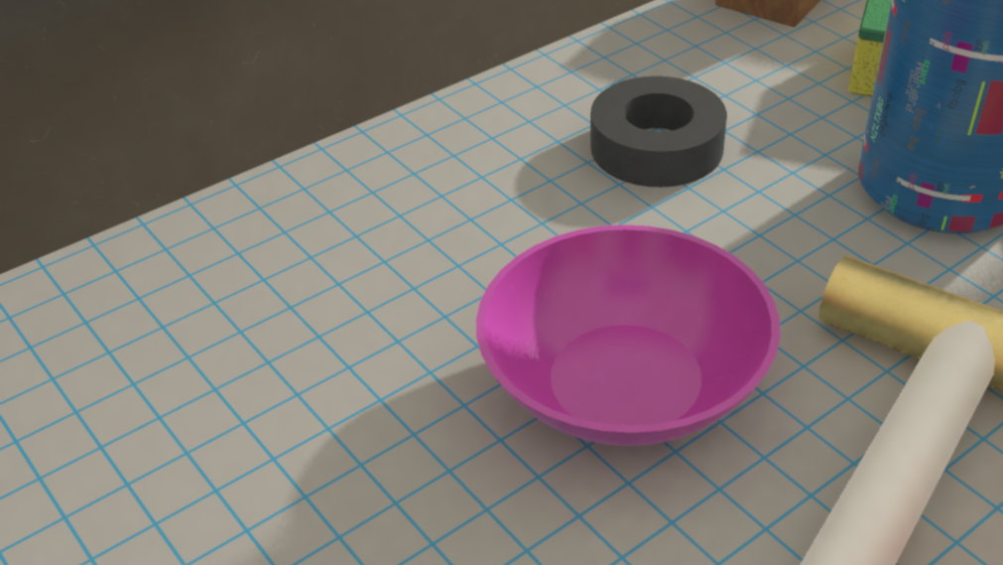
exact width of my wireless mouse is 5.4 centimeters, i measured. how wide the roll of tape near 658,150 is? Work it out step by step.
Depth ≈ 50.0 cm
Edge pixels: (590, 131), (725, 131)
Size in the image = 725 - 590 = 135 px
Focal length ≈ 1120 px
Actual size = depth * size in the image / focal length = 50.0 * 135 / 1120 = 6.0 cm
